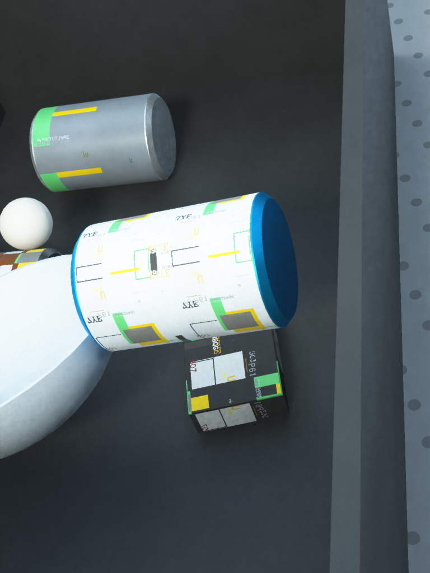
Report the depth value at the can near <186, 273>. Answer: 0.467 meters
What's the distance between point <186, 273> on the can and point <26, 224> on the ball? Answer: 0.24 meters
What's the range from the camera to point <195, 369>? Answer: 0.624 meters
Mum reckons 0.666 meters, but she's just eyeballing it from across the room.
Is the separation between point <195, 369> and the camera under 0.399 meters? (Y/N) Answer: N
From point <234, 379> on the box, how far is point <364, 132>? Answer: 0.215 meters
